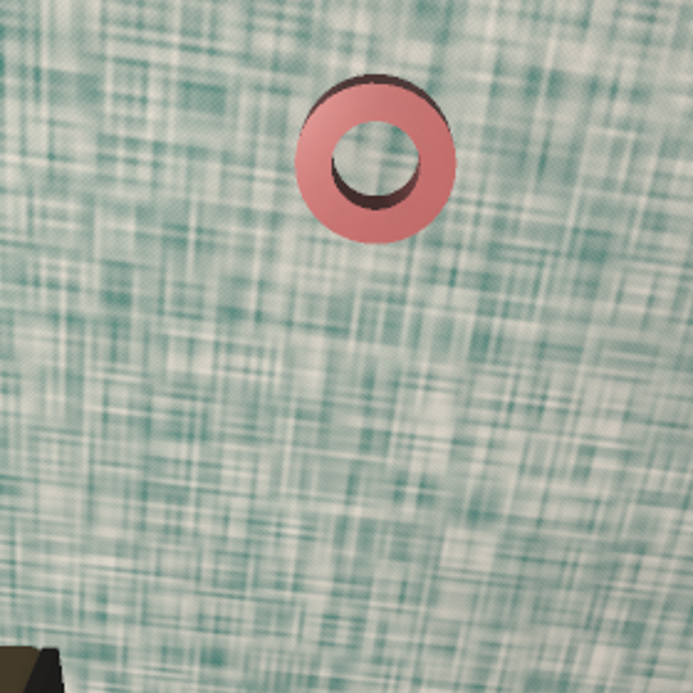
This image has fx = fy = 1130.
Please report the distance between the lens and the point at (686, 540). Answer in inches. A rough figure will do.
19
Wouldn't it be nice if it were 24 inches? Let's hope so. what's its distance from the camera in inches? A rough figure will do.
19
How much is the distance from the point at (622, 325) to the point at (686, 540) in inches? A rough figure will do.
4
